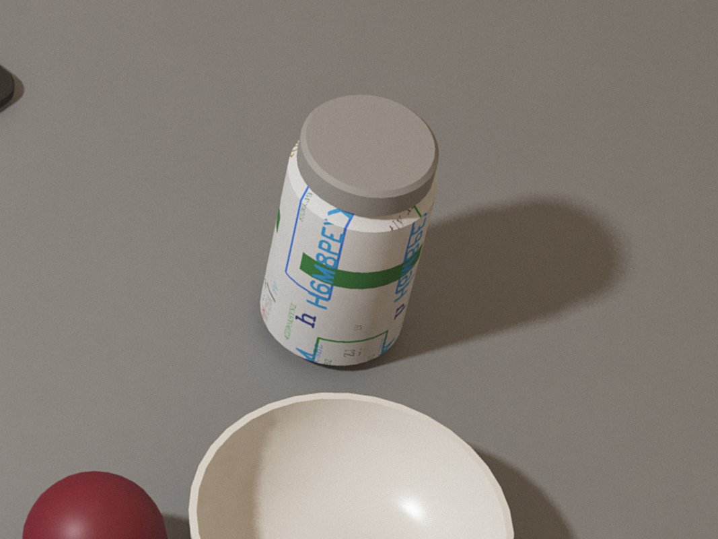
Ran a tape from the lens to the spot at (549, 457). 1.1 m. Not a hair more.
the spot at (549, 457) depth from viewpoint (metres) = 1.1
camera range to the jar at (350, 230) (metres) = 1.1
